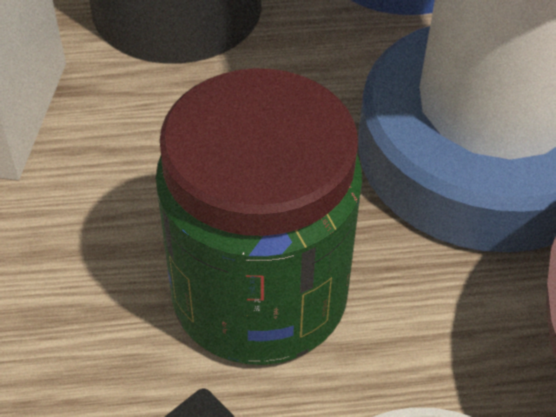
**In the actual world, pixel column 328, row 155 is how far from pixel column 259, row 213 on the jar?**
It's about 0.031 m.

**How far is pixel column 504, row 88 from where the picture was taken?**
0.359 m.

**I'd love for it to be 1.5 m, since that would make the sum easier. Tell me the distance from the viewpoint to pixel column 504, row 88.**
Pixel column 504, row 88 sits about 0.359 m away.

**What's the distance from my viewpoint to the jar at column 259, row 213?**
The depth is 0.293 m.

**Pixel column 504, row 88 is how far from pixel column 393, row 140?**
Approximately 0.053 m.

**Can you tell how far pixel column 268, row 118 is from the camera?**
Pixel column 268, row 118 sits about 0.316 m away.

